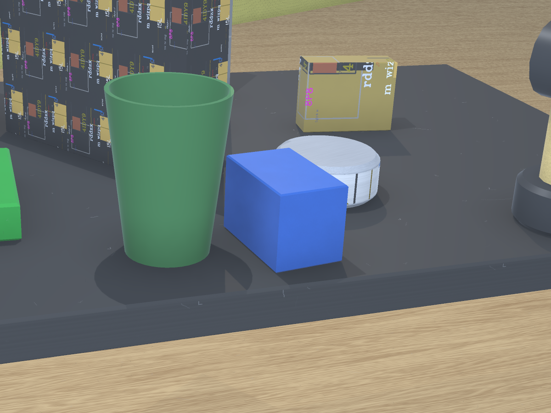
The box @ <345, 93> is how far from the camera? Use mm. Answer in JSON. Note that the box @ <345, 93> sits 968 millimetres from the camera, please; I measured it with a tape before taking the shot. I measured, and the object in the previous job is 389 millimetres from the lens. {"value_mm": 968}
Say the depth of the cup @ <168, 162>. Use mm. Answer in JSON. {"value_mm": 633}
